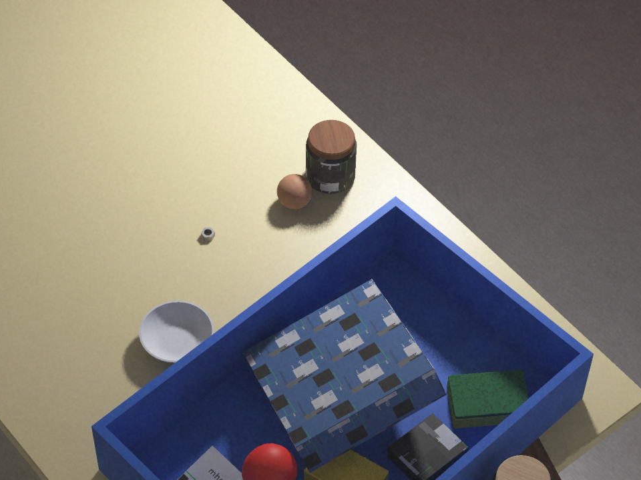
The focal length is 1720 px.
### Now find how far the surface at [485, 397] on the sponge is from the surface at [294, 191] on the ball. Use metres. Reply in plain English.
0.47 meters

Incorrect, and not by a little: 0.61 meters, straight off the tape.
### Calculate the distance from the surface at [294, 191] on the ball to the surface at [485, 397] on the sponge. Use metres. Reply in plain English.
It's 0.61 meters.

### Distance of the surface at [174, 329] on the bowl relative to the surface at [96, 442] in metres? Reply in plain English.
Straight line: 0.36 meters.

